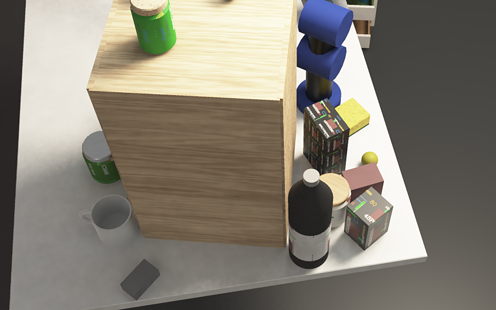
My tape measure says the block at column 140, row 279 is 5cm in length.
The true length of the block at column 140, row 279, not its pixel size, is 5cm.
